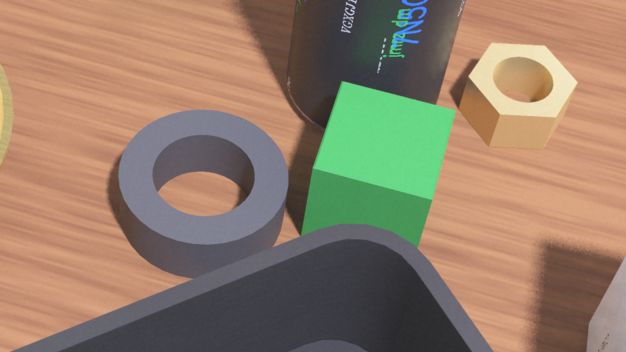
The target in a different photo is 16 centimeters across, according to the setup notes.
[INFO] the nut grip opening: 3 centimeters
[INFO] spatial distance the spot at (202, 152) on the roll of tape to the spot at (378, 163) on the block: 6 centimeters
